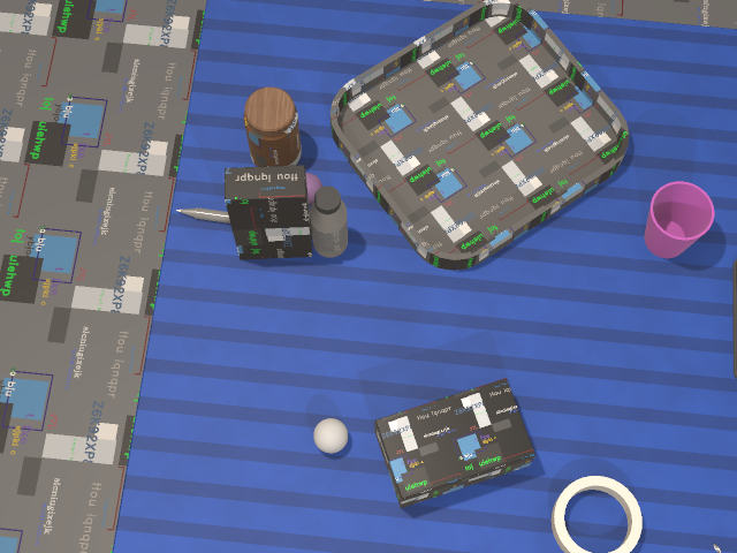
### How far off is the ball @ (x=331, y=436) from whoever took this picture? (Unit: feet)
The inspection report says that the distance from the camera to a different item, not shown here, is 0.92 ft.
About 5 ft.

